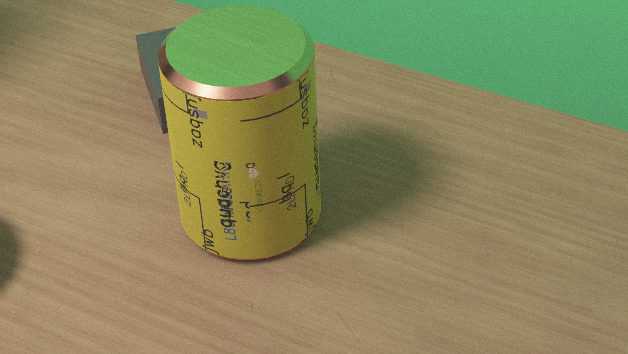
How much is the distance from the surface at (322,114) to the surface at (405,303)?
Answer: roughly 6.1 inches
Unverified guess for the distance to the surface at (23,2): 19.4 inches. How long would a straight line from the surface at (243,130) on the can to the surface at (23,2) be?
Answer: roughly 12.2 inches
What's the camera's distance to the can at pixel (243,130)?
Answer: roughly 22.4 inches
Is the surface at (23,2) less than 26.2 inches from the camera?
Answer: no
